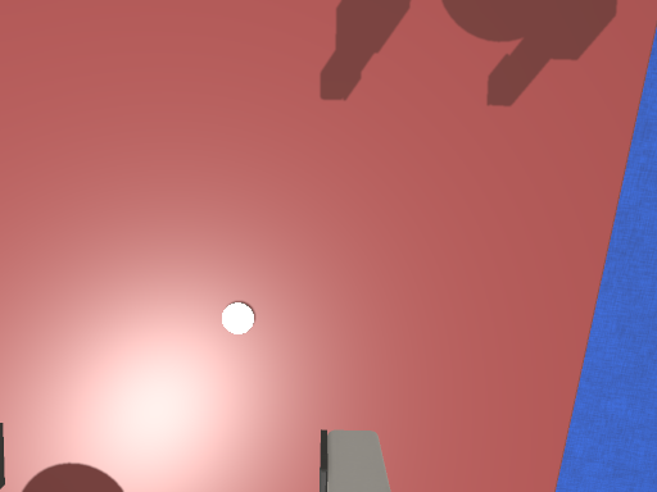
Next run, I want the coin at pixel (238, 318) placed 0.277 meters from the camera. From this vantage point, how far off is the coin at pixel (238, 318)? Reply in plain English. It's about 0.361 meters away.
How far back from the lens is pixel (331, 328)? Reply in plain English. 0.364 meters from the camera.
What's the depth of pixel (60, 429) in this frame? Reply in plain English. Around 0.374 meters.
